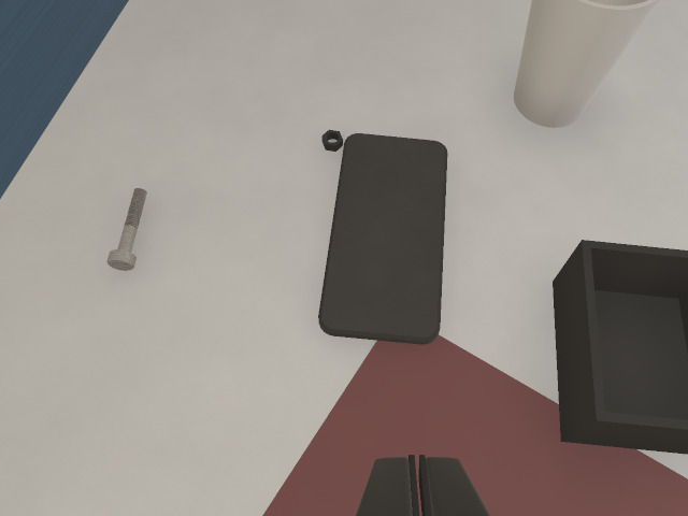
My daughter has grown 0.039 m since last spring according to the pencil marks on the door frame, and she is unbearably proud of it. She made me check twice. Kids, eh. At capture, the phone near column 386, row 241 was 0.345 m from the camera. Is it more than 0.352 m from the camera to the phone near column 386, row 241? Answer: Nope
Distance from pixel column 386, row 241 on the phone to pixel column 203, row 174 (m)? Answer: 0.129 m
